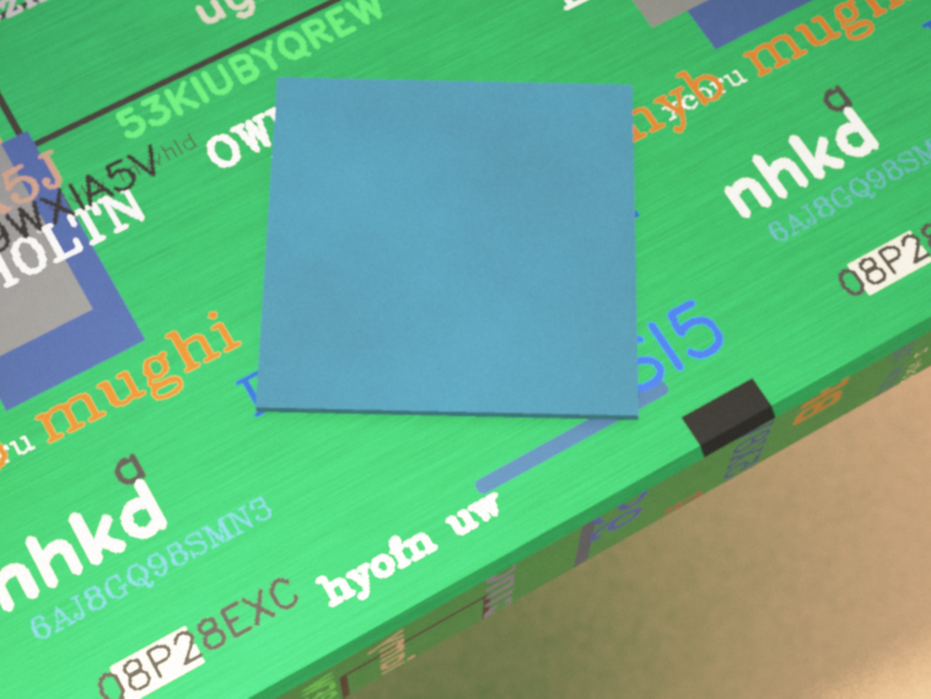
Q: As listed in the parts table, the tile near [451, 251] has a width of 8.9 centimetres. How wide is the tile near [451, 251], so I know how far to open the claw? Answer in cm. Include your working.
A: Real size ≈ 8.9 cm, as given
So the width is 8.9 cm.
